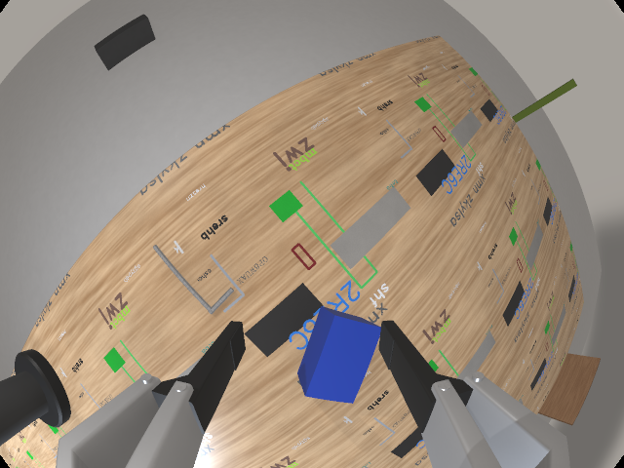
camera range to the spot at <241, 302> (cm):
16.2
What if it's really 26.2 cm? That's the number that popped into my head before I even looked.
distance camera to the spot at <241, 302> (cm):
16.2
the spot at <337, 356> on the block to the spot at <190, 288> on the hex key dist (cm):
11.1
